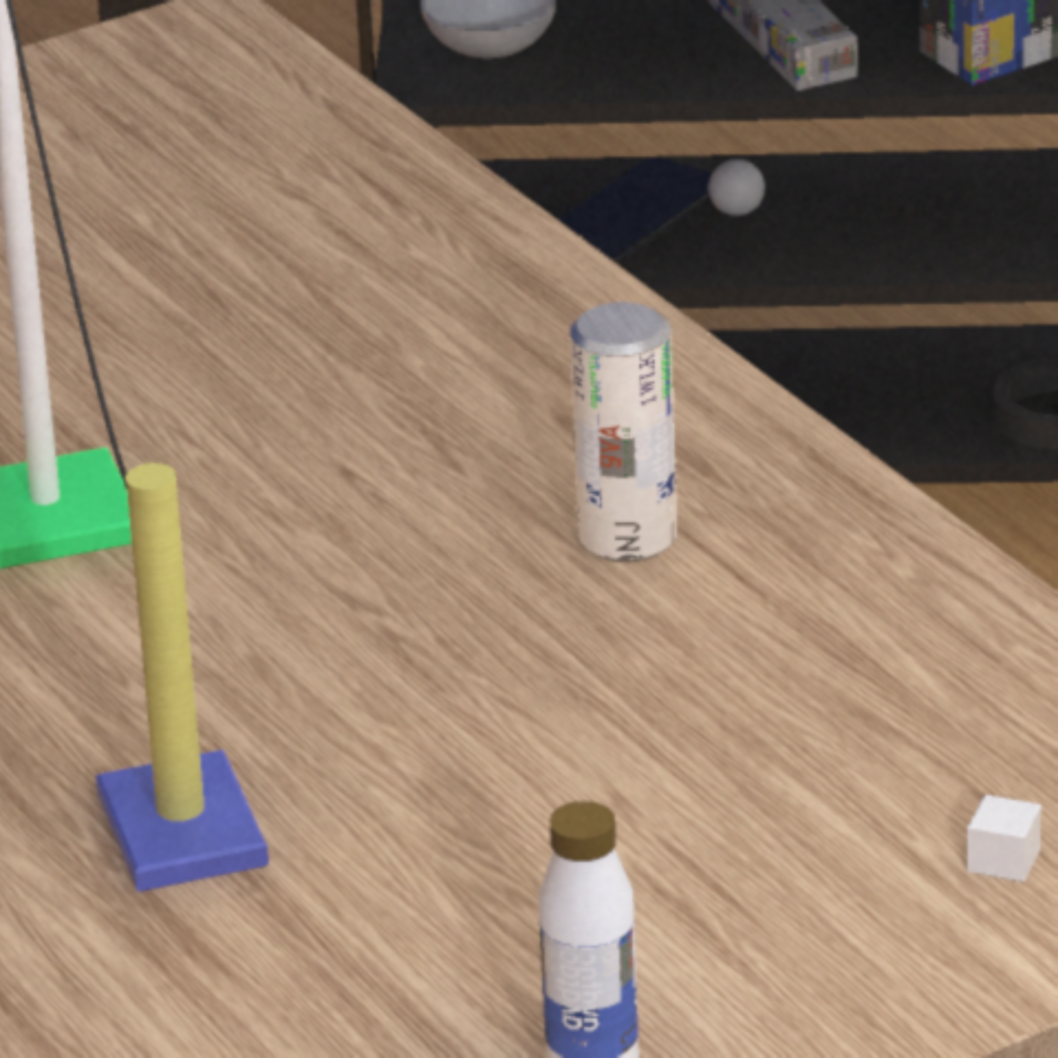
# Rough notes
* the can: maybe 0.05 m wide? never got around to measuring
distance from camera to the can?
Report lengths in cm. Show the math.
Actual span ≈ 5.2 cm
Opposite edges: (574, 433), (674, 430)
Span in the image = √((674 − 574)² + (433 − 430)²) = 100 px
Focal length ≈ 5580 px
Distance = focal length × actual span ÷ span in the image = 5580 × 5.2 ÷ 100 = 290.2 cm
